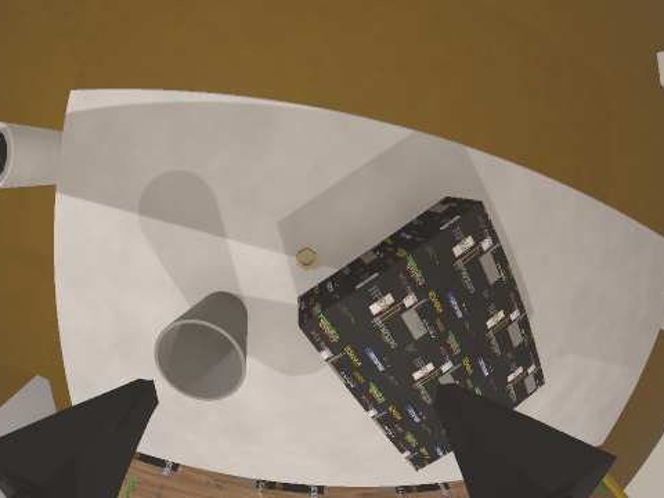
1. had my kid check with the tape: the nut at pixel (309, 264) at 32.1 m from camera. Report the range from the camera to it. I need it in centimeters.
Roughly 32.1 cm. The 32.1 m figure must have the wrong number or unit.
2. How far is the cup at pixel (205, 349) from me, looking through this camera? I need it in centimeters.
approx. 29.9 cm
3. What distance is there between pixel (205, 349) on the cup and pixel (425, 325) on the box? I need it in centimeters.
approx. 21.6 cm
